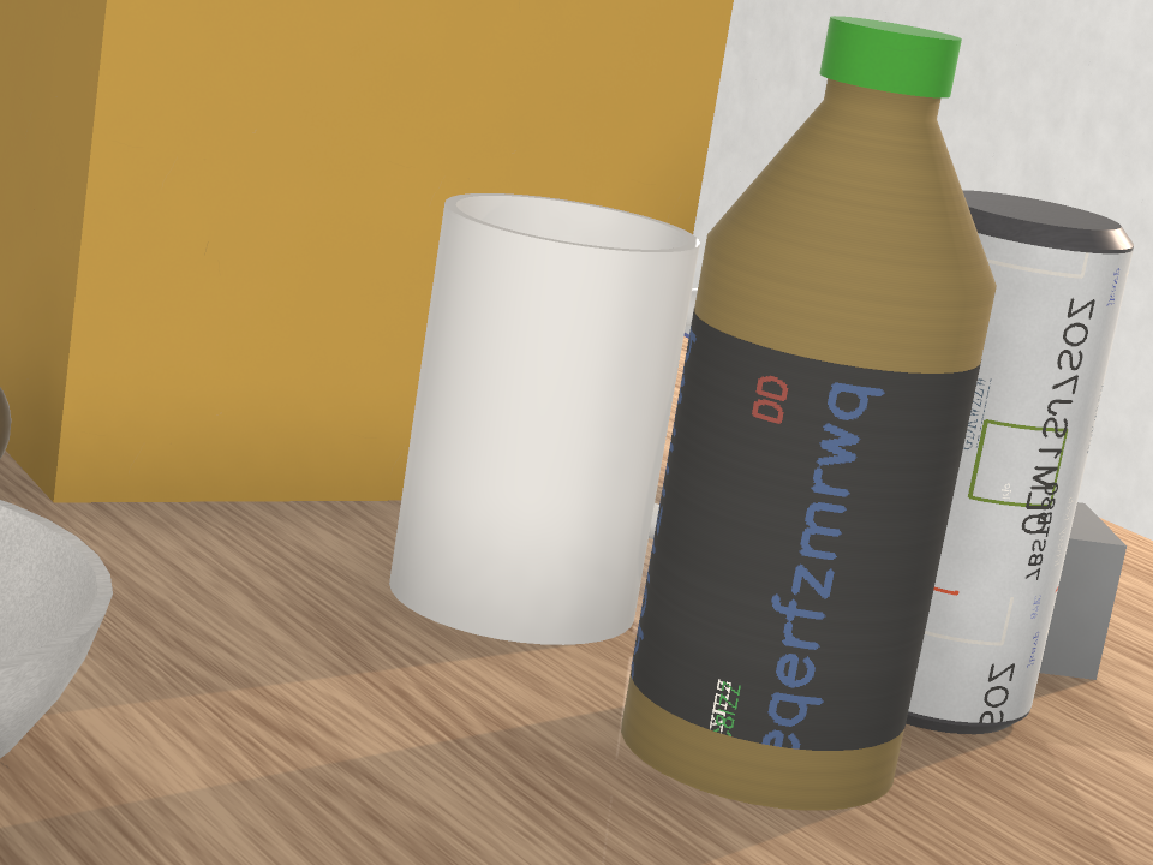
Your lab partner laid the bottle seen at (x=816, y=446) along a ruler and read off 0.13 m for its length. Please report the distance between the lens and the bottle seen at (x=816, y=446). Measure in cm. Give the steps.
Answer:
Physical size: about 13.0 cm (as stated)
Endpoints: (743, 802), (899, 24)
Apparent size = sqrt((899 - 743)^2 + (802 - 24)^2) = 793 px
Focal length: about 2340 px
Distance = focal length * physical size / apparent size = 2340 * 13.0 / 793 = 38.4 cm
